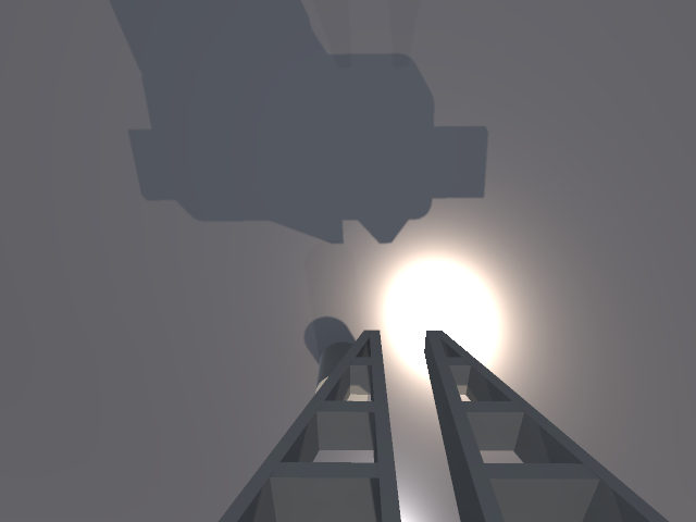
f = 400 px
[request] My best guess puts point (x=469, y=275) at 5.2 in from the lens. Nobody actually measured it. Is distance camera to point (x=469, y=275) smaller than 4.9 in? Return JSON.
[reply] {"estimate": false}
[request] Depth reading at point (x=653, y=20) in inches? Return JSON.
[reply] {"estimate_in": 5.2}
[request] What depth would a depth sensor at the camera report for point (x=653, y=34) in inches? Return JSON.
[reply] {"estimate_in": 5.3}
